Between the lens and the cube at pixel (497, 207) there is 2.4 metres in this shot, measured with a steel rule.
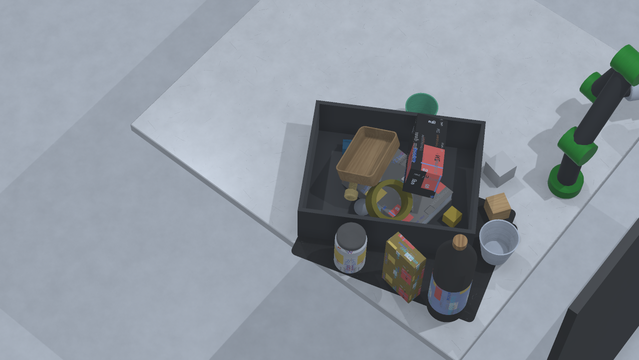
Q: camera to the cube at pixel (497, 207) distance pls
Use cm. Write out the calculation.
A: Depth = 240.0 cm (from the question)
So the depth is 240.0 cm.
